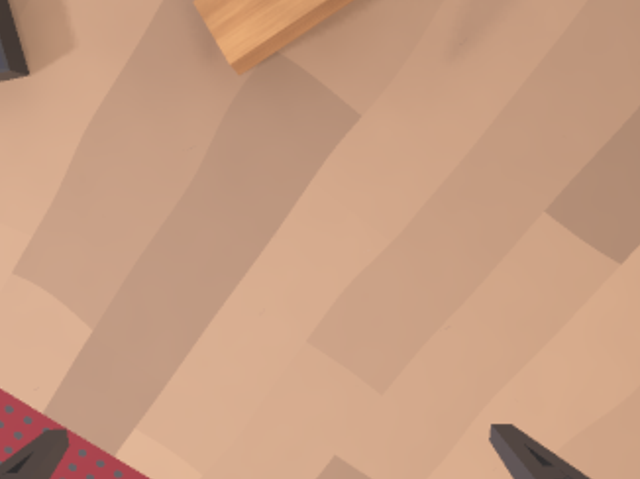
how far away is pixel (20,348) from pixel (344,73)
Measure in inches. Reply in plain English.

approx 9.2 in

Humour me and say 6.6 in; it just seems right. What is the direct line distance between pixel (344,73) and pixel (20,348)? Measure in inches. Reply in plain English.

The distance is about 9.2 in.

